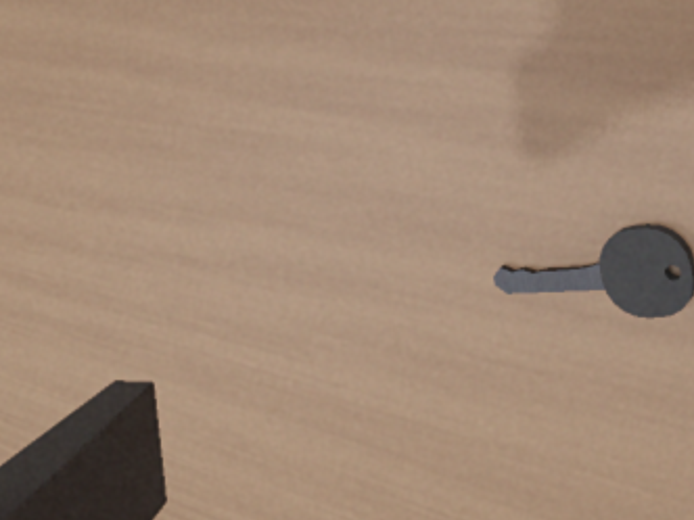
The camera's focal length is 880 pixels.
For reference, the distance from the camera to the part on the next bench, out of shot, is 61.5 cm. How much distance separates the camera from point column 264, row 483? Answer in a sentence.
Point column 264, row 483 is at a depth of 35 cm.
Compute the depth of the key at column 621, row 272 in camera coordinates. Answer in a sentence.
The distance from the camera to the key at column 621, row 272 is 21.2 cm.
